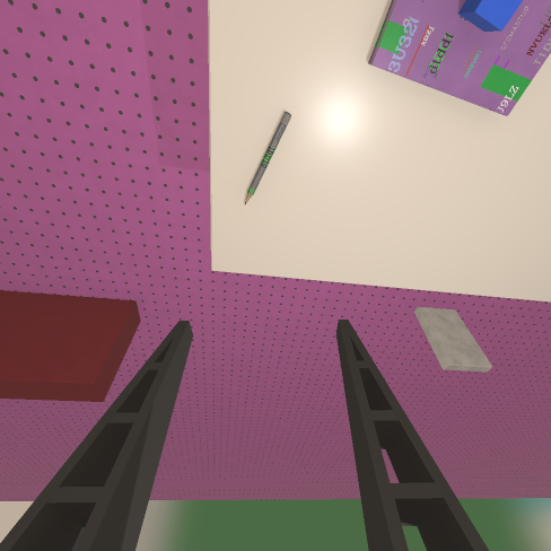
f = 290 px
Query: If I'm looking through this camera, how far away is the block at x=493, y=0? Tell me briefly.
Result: 9.4 in.
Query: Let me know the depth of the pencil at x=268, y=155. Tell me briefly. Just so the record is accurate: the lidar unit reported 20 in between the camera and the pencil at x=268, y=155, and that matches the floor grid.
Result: From what you told me, 20 in.
